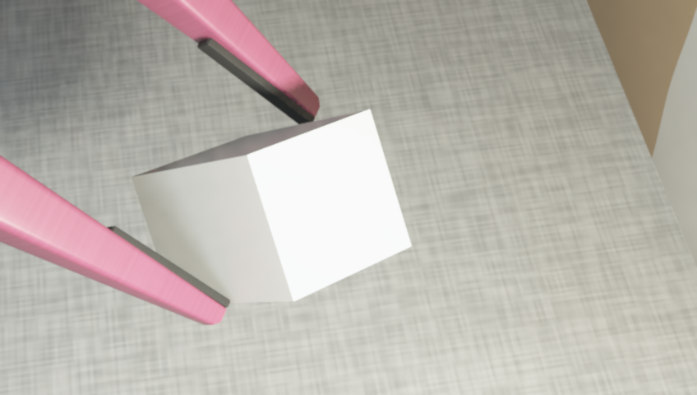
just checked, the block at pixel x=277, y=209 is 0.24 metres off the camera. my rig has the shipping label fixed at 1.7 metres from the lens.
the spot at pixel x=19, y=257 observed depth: 0.469 metres.
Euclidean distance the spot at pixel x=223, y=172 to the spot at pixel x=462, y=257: 0.237 metres.
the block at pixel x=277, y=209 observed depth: 0.24 metres.
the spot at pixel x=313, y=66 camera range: 0.529 metres.
